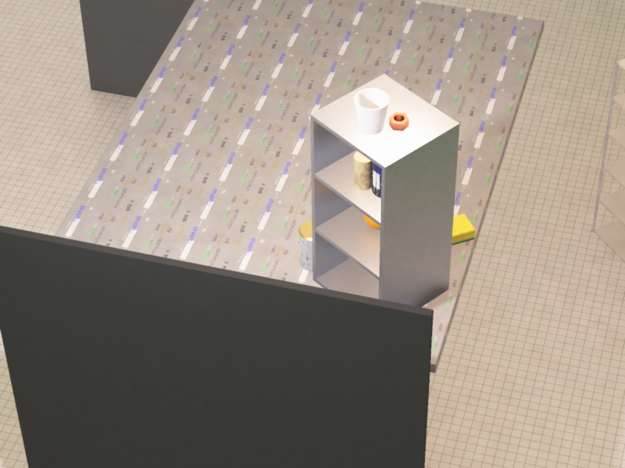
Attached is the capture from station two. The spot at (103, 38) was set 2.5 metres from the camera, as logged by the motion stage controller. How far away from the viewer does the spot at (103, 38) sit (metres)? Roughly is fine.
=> 2.5
